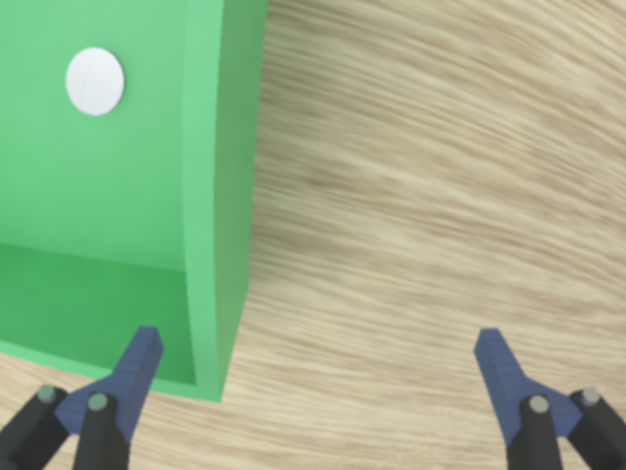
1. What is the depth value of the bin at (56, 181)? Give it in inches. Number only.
5.8
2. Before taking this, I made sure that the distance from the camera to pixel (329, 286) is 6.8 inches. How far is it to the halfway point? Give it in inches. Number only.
3.4
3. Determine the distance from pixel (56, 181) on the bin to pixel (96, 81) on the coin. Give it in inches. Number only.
1.9
